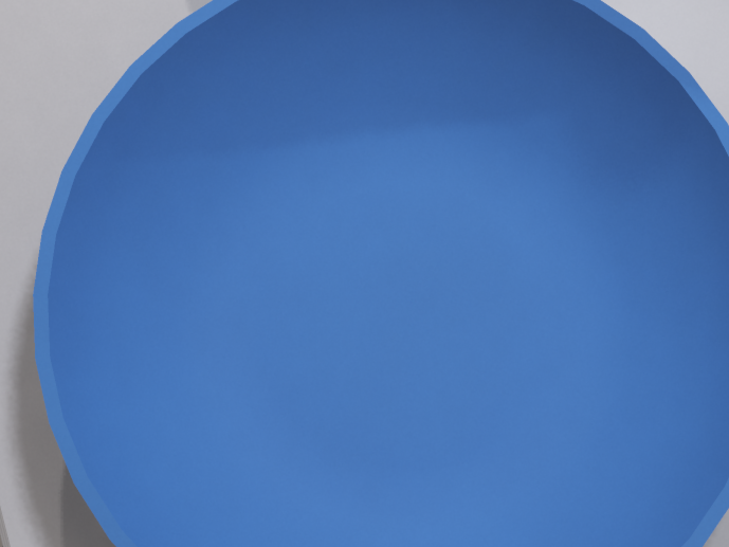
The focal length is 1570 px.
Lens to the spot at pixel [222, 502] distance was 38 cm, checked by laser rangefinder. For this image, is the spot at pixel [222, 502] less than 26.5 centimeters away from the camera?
No.
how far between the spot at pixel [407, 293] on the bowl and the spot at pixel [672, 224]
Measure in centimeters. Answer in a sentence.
In the real scene, the spot at pixel [407, 293] on the bowl and the spot at pixel [672, 224] are separated by 6.8 centimeters, point to point.
